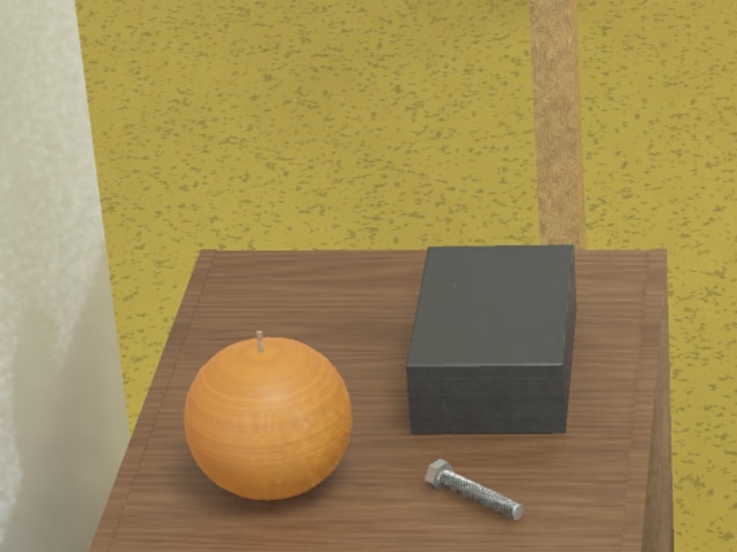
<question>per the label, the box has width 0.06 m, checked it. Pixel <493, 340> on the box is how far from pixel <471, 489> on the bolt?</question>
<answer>Roughly 0.07 m</answer>
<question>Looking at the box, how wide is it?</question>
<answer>0.06 m</answer>
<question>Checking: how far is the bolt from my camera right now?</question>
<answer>Roughly 1.05 m</answer>
